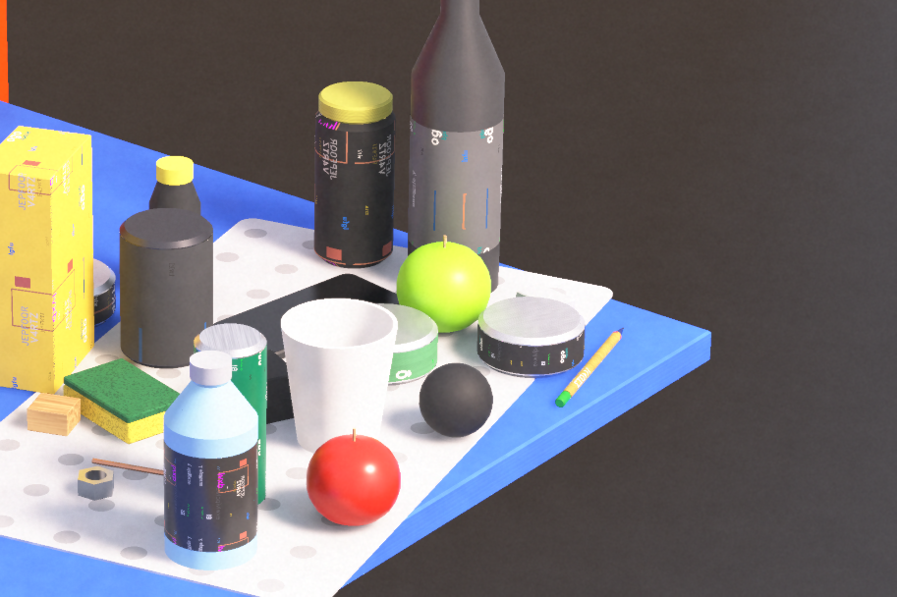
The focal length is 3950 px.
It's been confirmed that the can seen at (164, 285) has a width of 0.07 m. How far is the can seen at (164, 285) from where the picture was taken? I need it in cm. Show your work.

Real span = 7.0 cm (as stated)
Endpoints: (120, 288), (212, 288)
Apparent span = 212 - 120 = 92 px
Distance from the camera = focal length * real span / apparent span = 3950 * 7.0 / 92 = 300.5 cm
